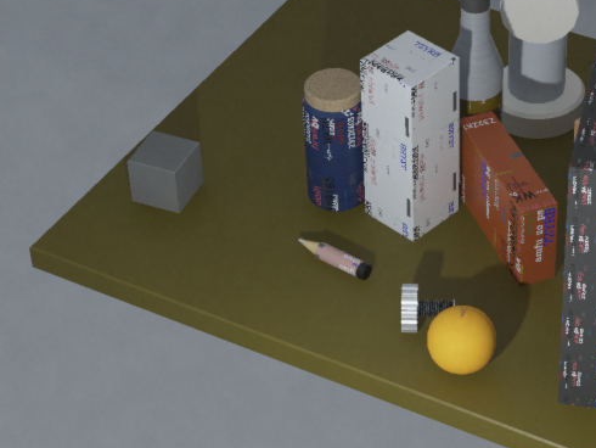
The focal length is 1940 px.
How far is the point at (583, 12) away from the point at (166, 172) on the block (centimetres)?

207 cm

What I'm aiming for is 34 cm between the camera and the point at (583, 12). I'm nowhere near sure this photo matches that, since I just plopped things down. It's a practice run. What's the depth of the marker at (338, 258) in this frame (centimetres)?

198 cm

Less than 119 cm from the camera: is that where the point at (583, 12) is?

no

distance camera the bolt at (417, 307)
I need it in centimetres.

190 cm

